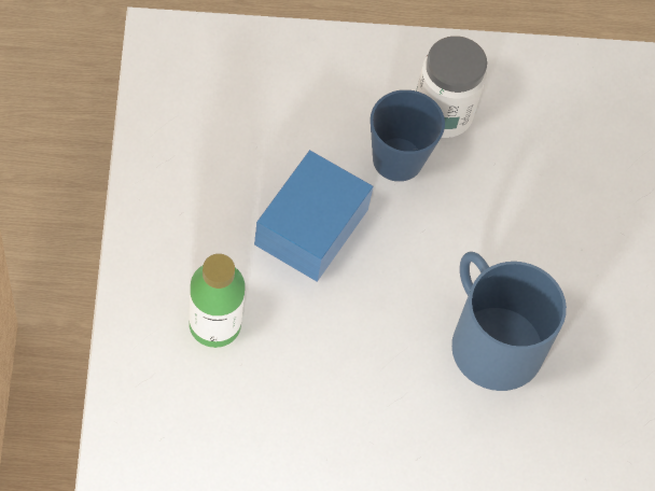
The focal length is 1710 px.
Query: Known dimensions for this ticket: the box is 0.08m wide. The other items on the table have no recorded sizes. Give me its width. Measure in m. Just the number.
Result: 0.08
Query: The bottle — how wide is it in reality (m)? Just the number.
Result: 0.05
